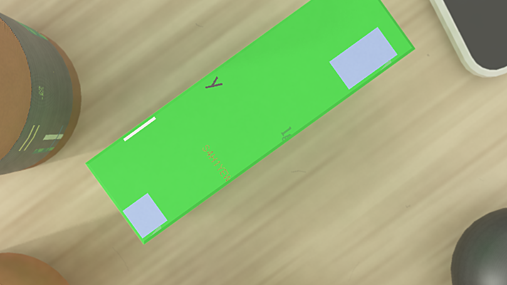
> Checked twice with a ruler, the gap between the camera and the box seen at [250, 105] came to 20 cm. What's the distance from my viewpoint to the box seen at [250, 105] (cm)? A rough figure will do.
20
